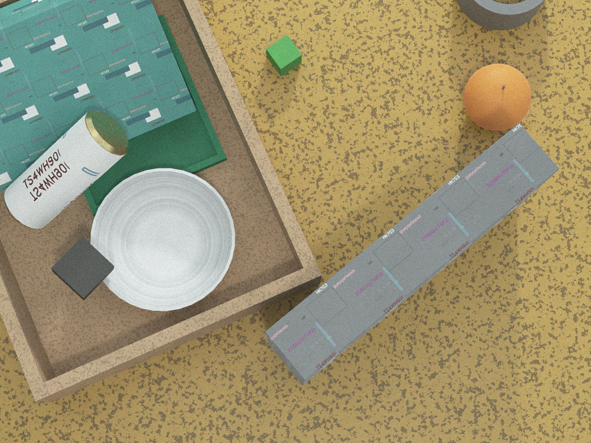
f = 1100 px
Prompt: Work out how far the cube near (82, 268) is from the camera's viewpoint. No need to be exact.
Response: 106 cm.

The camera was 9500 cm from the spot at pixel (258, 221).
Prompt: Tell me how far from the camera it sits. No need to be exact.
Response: I think there's been a mix-up: it looks like 115 cm, not 9500 cm.

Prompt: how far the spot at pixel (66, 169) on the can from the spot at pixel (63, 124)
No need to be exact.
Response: 7 cm.

